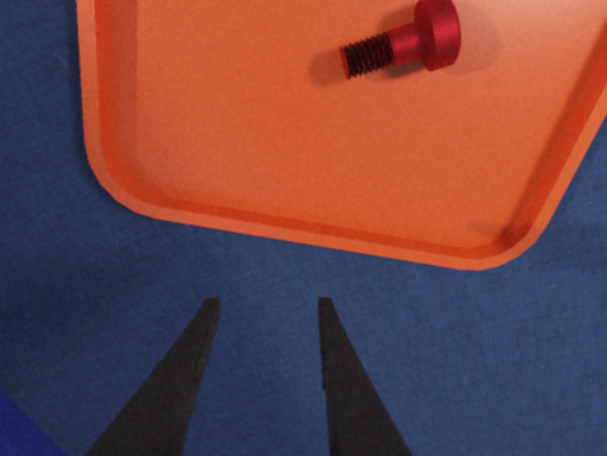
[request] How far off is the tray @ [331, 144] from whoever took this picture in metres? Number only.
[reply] 0.22
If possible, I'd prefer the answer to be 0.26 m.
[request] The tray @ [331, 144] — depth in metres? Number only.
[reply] 0.22
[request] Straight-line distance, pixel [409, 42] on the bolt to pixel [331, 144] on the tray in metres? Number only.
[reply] 0.06
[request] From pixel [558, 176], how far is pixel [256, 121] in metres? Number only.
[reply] 0.17
